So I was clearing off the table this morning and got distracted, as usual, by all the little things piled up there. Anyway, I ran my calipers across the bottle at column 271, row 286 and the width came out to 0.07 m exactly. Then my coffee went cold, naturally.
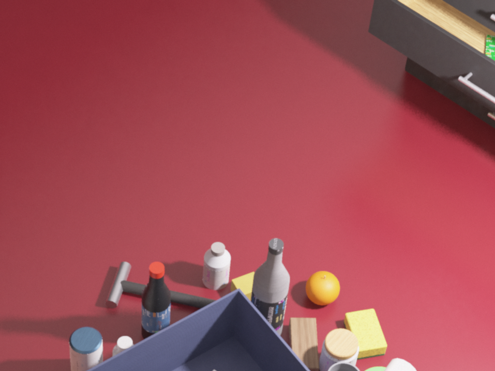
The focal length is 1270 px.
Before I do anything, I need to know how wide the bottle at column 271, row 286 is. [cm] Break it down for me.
Actual size: about 7.0 cm (from the question)
So the width is 7.0 cm.
